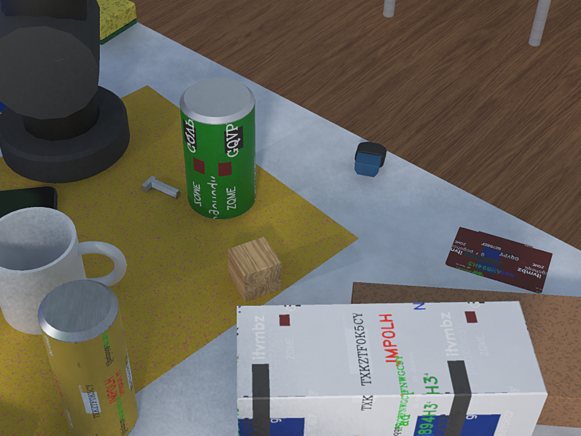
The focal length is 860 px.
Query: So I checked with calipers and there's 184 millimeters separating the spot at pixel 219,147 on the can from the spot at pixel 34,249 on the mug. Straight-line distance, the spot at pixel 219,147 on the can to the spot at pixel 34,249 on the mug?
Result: 184 millimeters
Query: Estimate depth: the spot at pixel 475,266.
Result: 779 millimeters
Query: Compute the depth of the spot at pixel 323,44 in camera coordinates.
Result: 2190 millimeters
